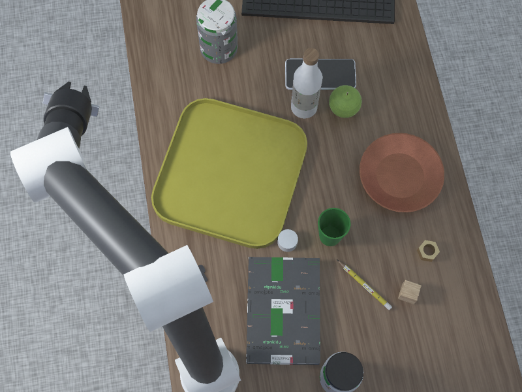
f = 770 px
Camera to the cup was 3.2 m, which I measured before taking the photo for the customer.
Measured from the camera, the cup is 3.2 m away.
